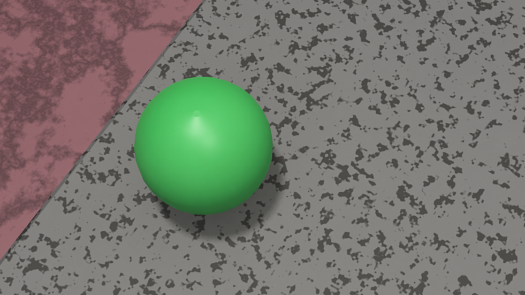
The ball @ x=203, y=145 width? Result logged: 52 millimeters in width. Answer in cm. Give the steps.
Physical span ≈ 5.2 cm, as given
No estimate is needed, so the answer is 5.2 cm.
